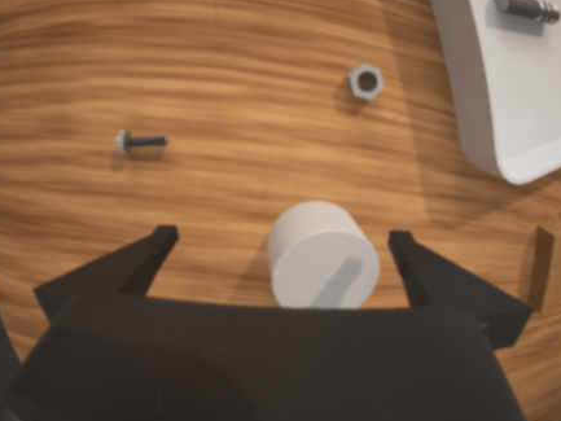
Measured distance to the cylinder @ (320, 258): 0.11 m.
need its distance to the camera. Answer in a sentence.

It's 0.11 m, as stated.

